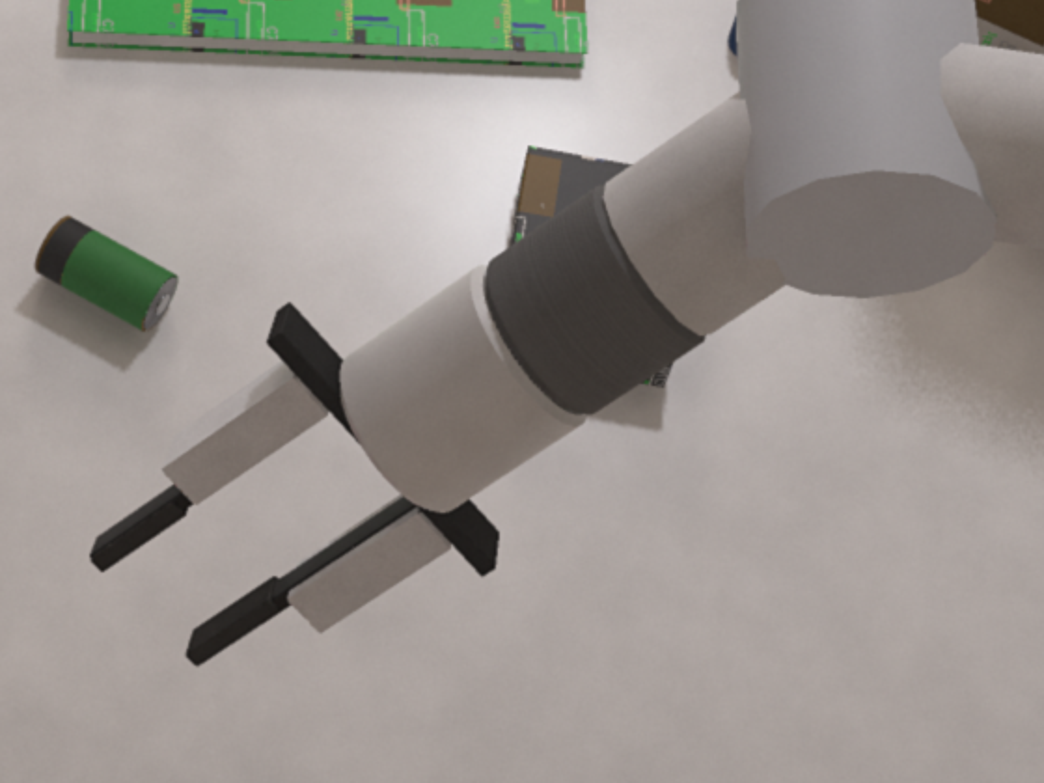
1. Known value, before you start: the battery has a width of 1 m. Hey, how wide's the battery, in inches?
It looks closer to 1 inch, so I'd double-check that 1 m.
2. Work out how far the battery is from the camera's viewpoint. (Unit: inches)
35.6 inches
